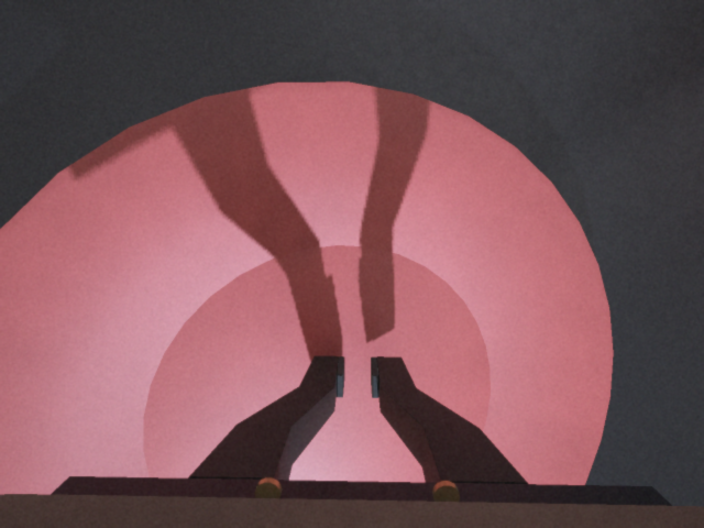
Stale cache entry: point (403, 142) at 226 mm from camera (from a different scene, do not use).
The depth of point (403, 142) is 128 mm.
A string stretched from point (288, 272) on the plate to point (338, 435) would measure 74 mm.
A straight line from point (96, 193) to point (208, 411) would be 86 mm long.
